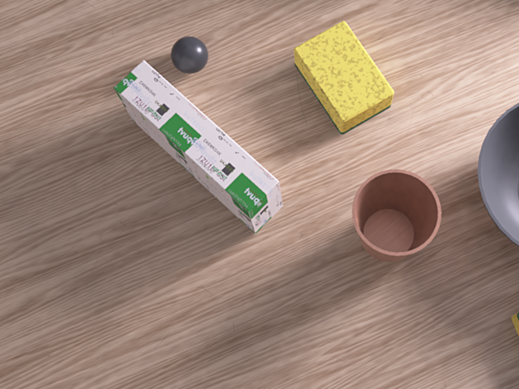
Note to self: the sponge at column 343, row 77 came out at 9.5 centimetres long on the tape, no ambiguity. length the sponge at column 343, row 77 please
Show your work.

Actual size = 9.5 cm (from the question)
So the length is 9.5 cm.
